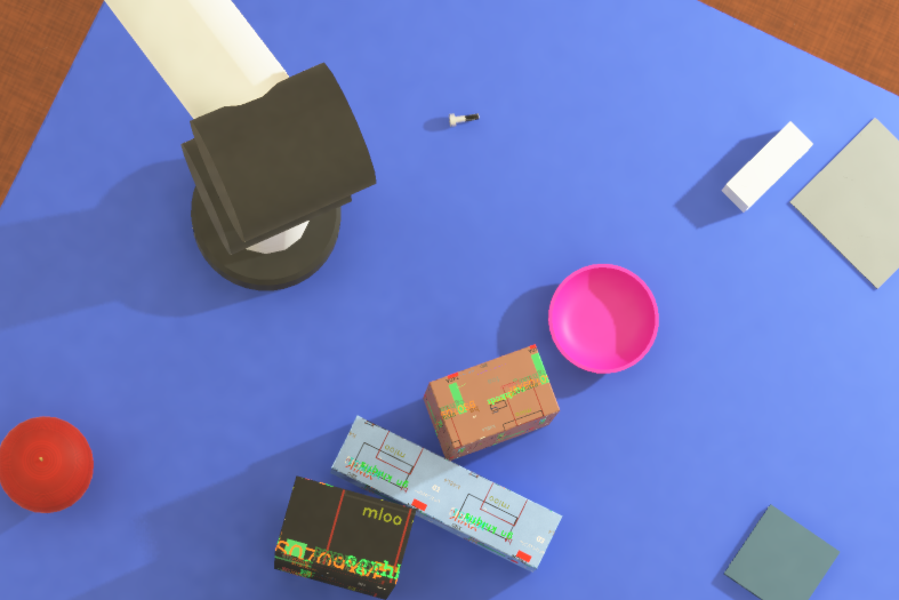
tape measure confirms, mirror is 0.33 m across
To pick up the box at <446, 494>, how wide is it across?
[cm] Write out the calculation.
Depth ≈ 234.4 cm
Opposite edges: (431, 523), (460, 465)
Span in the image = √((460 - 431)² + (523 - 465)²) = 65 px
Focal length ≈ 2880 px
Actual span = depth · span in the image / focal length = 234.4 · 65 / 2880 = 5.3 cm
